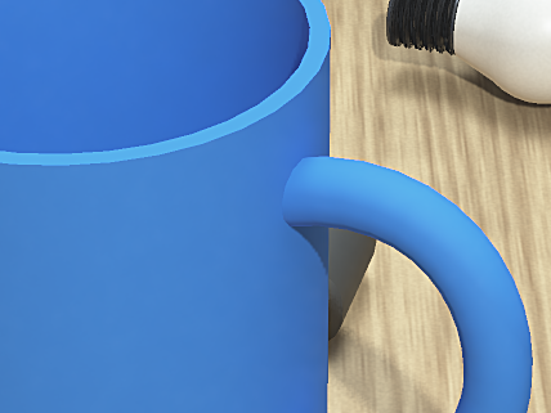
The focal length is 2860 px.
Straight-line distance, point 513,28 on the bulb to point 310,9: 13.7 cm.
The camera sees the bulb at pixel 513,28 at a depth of 55 cm.
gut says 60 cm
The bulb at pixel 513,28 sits 55 cm from the camera.
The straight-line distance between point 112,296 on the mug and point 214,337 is 1.8 cm.
